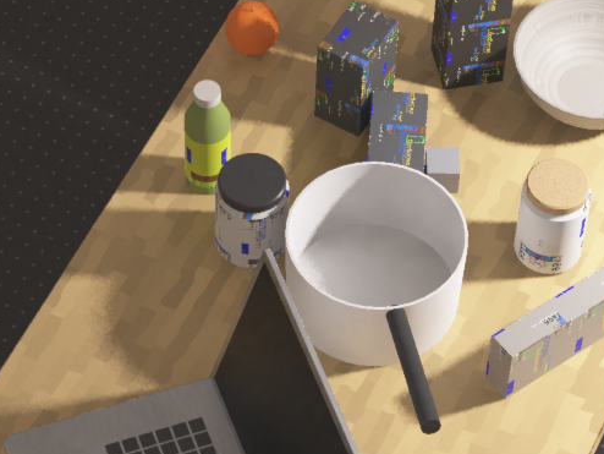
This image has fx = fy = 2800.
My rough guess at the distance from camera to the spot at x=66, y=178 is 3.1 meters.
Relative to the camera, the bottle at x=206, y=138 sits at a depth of 3.2 meters.
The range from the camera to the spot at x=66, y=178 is 4.2 meters.
